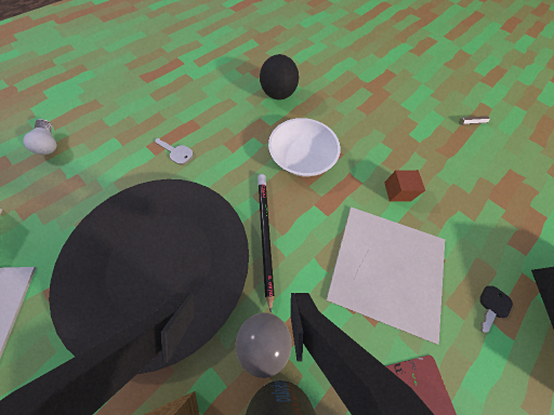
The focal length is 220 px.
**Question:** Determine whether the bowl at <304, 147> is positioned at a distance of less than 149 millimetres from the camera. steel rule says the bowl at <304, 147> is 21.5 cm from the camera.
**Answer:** No.

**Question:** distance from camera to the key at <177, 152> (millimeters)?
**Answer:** 207

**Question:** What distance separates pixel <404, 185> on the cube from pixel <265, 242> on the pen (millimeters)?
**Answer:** 121

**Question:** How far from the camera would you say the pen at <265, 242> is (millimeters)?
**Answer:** 171

